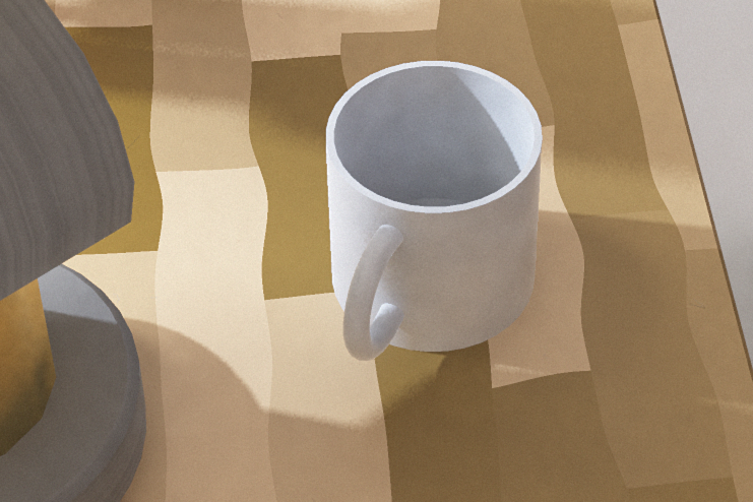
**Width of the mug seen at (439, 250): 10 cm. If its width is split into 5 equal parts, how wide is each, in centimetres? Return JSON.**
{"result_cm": 2}

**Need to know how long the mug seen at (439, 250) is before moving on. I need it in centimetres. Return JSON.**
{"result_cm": 14.2}

